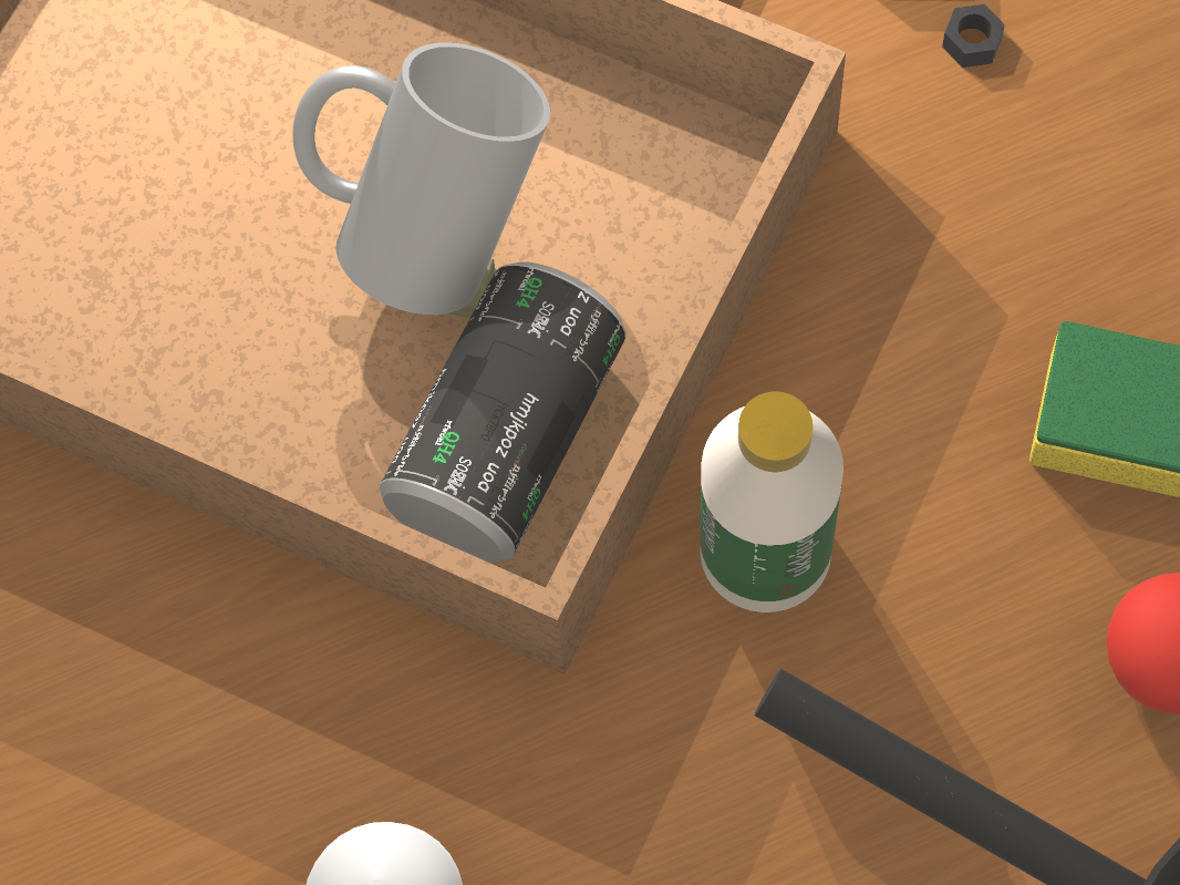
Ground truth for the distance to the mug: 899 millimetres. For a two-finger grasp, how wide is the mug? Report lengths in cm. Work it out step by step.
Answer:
Distance = 89.9 cm, as given
Endpoints: (295, 117), (511, 209)
Span in the image = √((511 - 295)² + (209 - 117)²) = 235 px
Focal length ≈ 2810 px
True span = distance × span in the image / focal length = 89.9 × 235 / 2810 = 7.5 cm
